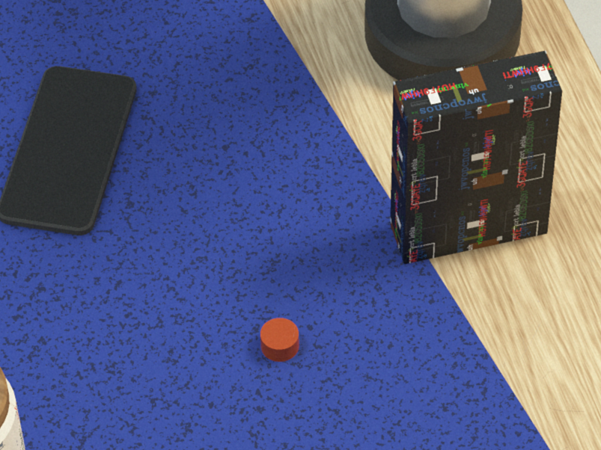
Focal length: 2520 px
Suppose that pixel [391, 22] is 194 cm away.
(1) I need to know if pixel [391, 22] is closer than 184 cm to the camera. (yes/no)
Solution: No.
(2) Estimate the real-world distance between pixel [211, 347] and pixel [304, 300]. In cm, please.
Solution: Approx. 8 cm.
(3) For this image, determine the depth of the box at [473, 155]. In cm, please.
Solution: Approx. 176 cm.
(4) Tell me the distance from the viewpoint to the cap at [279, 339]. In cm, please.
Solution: Approx. 179 cm.
